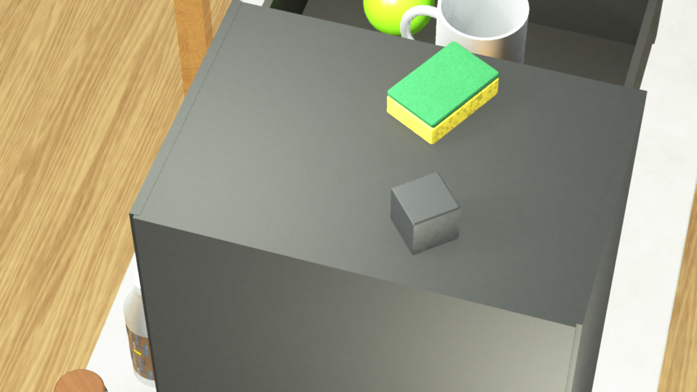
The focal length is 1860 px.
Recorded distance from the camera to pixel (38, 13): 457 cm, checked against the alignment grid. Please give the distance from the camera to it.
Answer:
457 cm
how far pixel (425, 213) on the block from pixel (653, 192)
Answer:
103 cm
